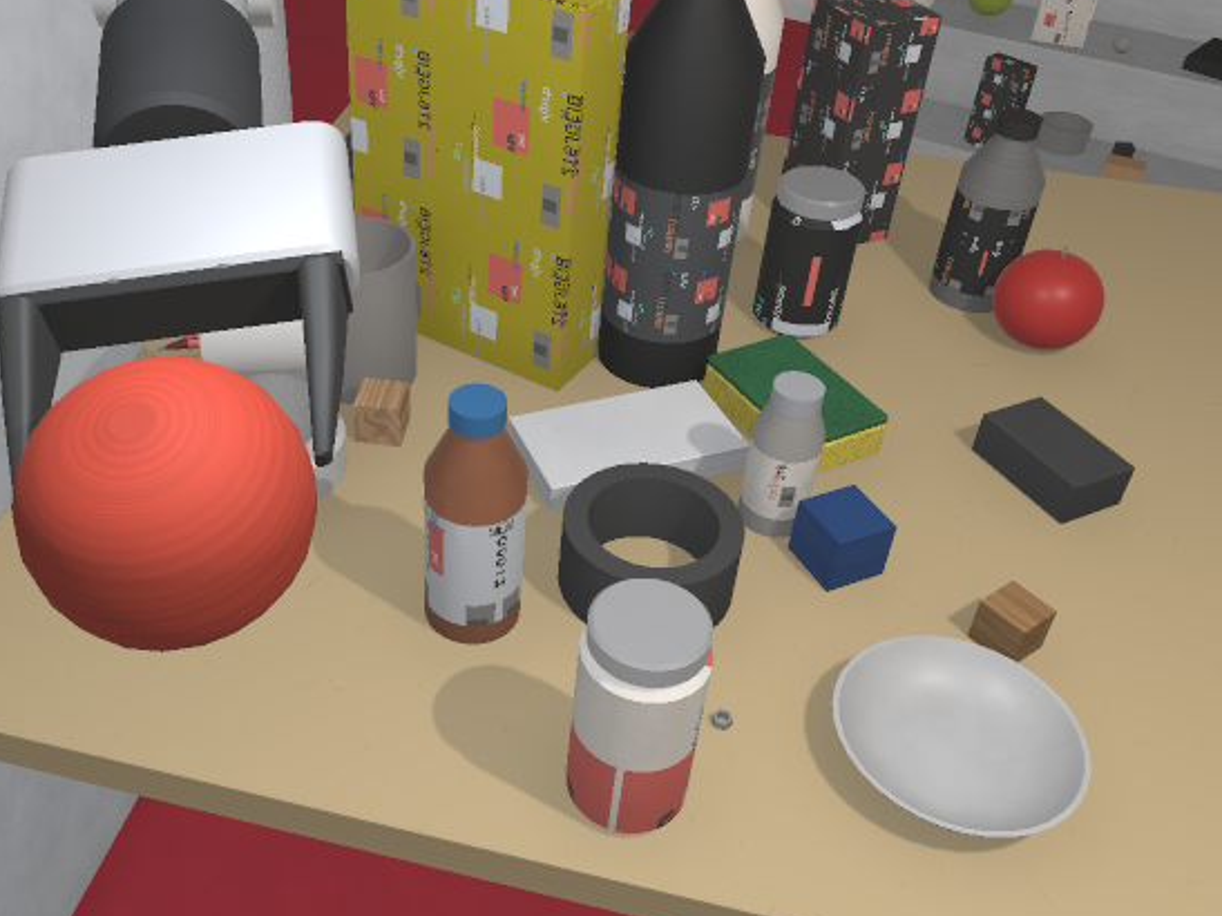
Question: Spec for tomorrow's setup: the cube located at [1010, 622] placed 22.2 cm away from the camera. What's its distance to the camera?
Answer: ~68.3 cm.

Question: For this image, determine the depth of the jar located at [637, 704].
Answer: ~54.1 cm.

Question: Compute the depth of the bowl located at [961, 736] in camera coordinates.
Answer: ~65.2 cm.

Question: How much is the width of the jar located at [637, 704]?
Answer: ~5.7 cm.

